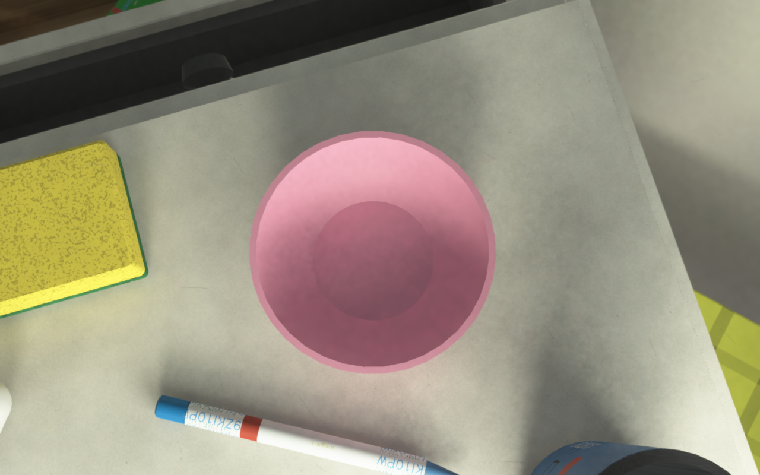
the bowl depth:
0.448 m
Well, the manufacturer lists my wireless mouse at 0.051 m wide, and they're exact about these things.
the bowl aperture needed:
0.106 m
